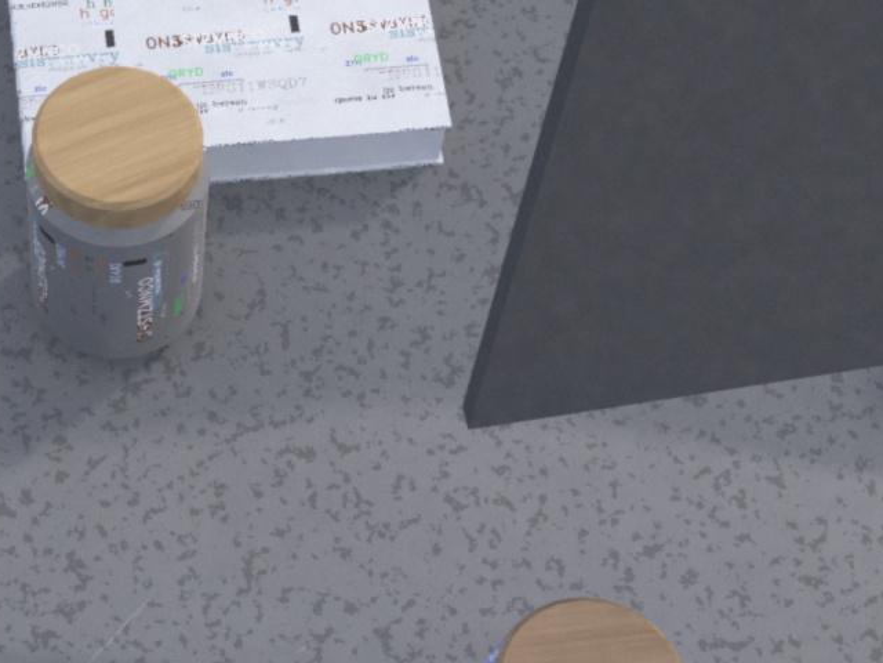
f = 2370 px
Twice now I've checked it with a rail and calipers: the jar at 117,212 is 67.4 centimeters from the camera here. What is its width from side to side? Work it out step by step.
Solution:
Distance = 67.4 cm, as given
Endpoints: (28, 212), (206, 212)
Span in the image = 206 - 28 = 178 px
Real span = distance * span in the image / focal length = 67.4 * 178 / 2370 = 5.1 cm
